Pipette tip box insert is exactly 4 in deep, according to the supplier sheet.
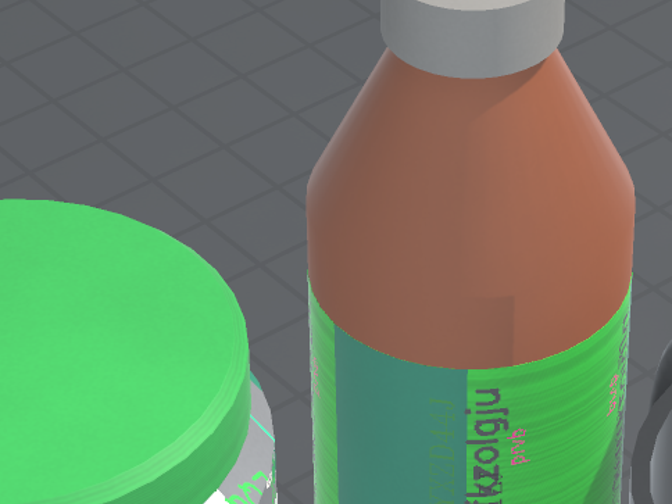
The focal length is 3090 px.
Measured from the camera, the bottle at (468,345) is 20 in away.
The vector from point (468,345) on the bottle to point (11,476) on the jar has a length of 4 in.
